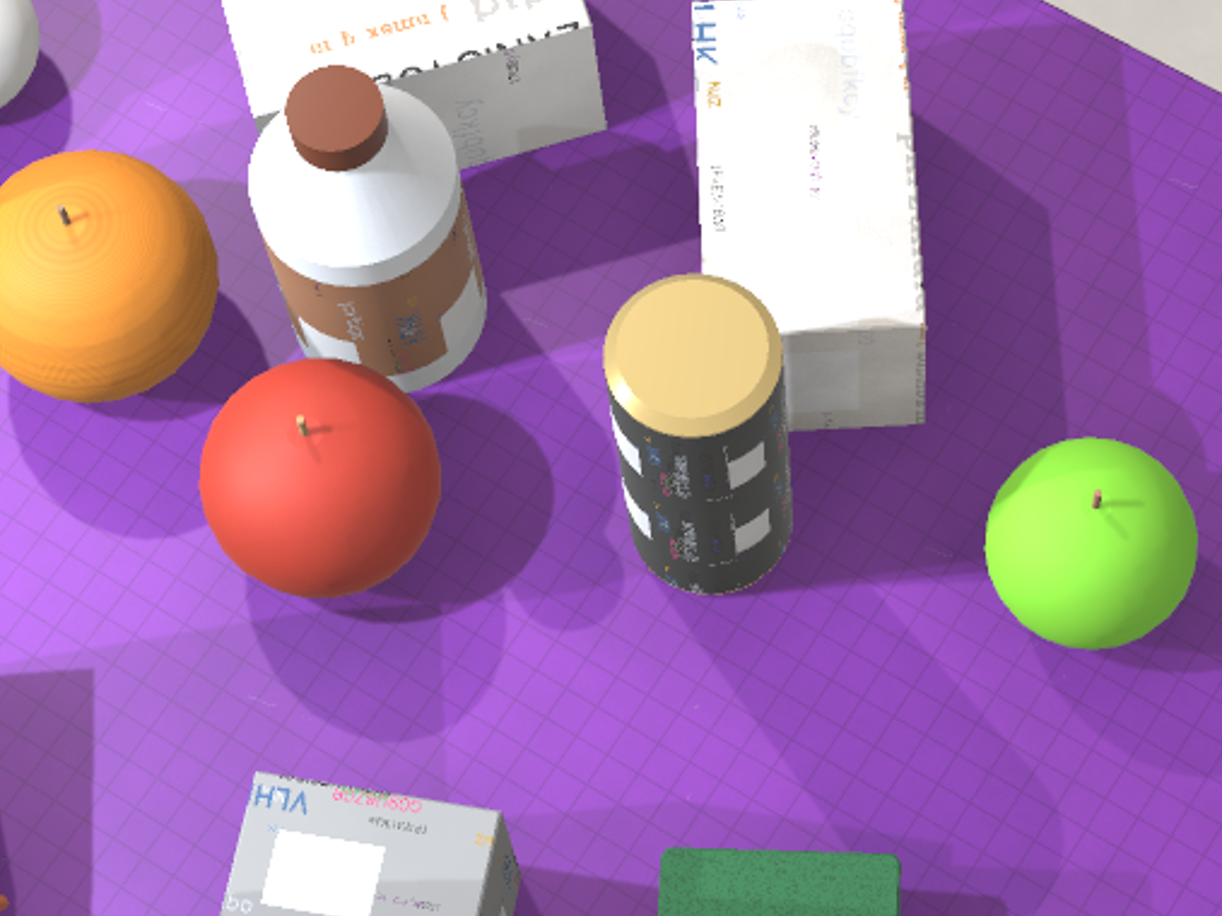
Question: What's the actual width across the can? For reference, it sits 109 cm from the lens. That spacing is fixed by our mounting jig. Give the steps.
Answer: Depth = 109.0 cm (given)
Edge pixels: (619, 441), (787, 428)
Size in the image = sqrt((787 - 619)^2 + (441 - 428)^2) = 169 px
Focal length: about 3650 px
Actual size = depth * size in the image / focal length = 109.0 * 169 / 3650 = 5.0 cm
